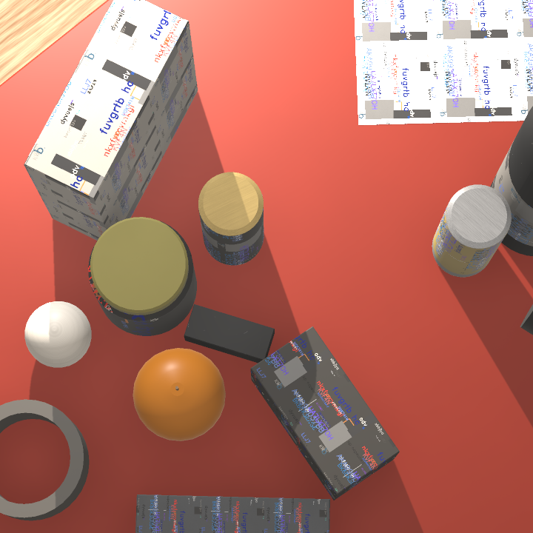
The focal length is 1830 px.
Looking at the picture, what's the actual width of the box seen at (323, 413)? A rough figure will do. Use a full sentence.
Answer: Edge to edge, the box seen at (323, 413) spans 7 centimetres.
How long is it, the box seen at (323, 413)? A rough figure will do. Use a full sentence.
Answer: The overall length of the box seen at (323, 413) works out to 13 centimetres.
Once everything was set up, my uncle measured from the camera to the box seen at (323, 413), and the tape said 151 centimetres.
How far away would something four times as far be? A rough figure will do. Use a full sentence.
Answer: It works out to 604 centimetres.
